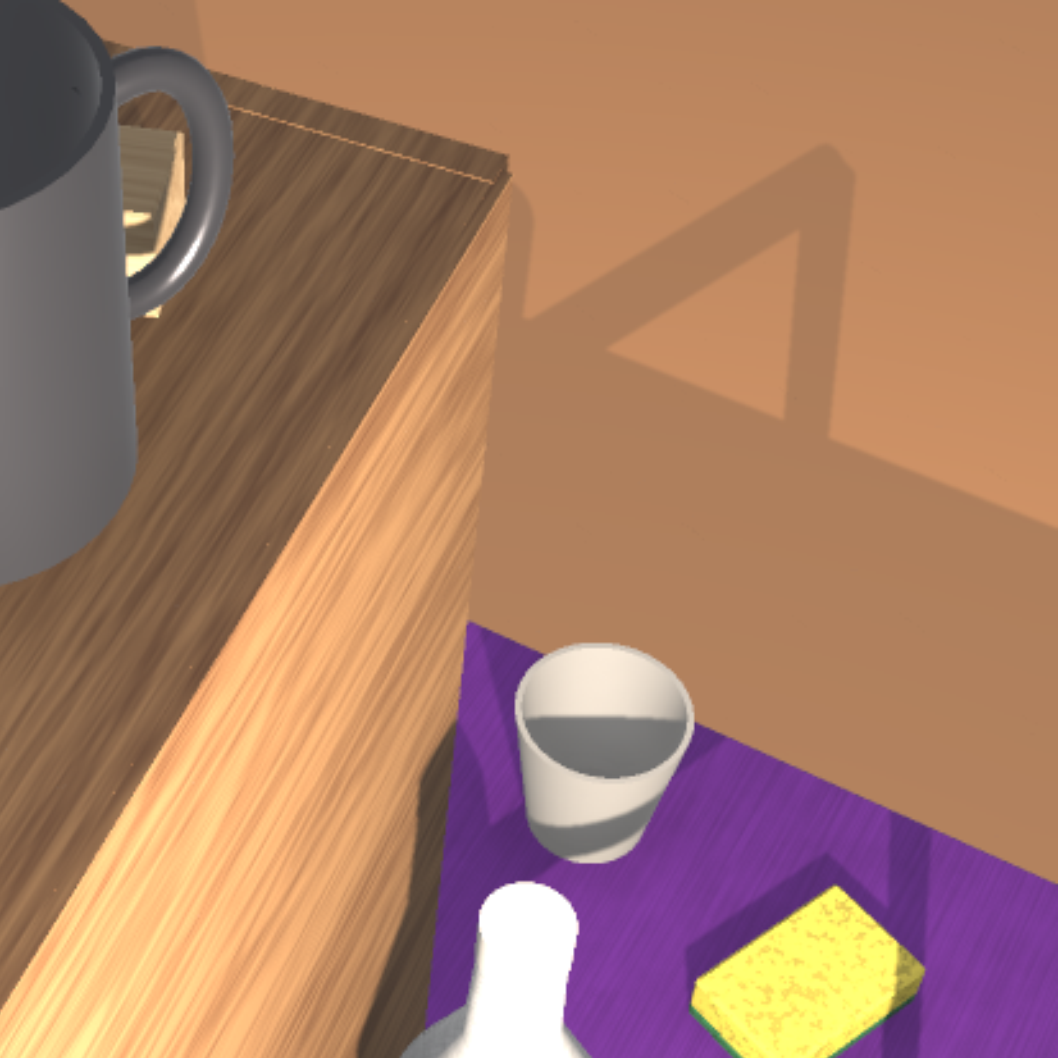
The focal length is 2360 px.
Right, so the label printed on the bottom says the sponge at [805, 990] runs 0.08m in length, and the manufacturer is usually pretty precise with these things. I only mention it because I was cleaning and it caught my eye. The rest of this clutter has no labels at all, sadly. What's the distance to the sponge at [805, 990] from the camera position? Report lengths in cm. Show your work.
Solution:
Actual size ~ 8.0 cm (as stated)
Endpoints: (725, 1048), (884, 932)
Apparent size = sqrt((884 - 725)**2 + (1048 - 932)**2) = 197 px
Depth = focal length * actual size / apparent size = 2360 * 8.0 / 197 = 95.8 cm
